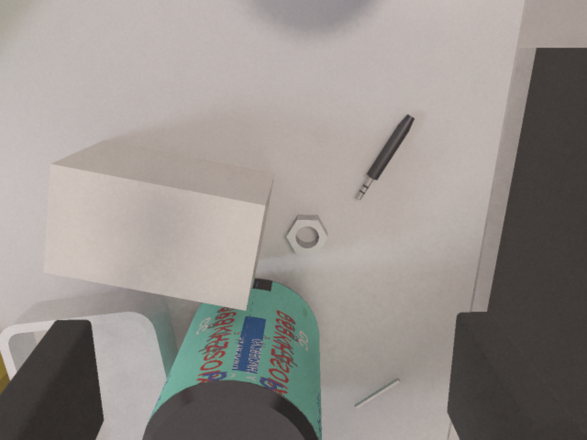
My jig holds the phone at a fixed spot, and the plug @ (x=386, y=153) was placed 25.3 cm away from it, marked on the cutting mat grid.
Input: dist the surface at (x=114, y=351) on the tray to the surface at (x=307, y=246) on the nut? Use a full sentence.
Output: In the real scene, the surface at (x=114, y=351) on the tray and the surface at (x=307, y=246) on the nut are separated by 11.6 cm, point to point.
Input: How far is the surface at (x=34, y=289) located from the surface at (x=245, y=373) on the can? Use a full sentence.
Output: The vector from the surface at (x=245, y=373) on the can to the surface at (x=34, y=289) has a length of 14.6 cm.
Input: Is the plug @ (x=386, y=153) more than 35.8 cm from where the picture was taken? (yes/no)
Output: No
